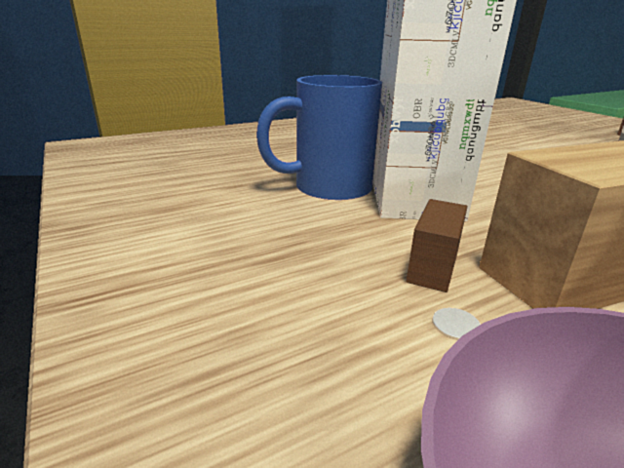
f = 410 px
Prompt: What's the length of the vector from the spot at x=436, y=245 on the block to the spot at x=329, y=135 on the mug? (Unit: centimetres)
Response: 14.1 centimeters

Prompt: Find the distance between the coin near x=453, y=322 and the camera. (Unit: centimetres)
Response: 20.6 centimeters

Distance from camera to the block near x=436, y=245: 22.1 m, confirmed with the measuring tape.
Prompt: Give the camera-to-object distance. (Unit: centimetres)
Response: That 22.1 m doesn't fit this picture. I'd estimate 22.1 centimeters.

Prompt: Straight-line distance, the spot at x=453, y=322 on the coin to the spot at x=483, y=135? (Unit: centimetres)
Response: 14.4 centimeters

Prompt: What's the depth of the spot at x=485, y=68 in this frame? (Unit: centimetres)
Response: 26.3 centimeters

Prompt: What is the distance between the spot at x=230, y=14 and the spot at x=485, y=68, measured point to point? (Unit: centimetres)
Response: 237.5 centimeters

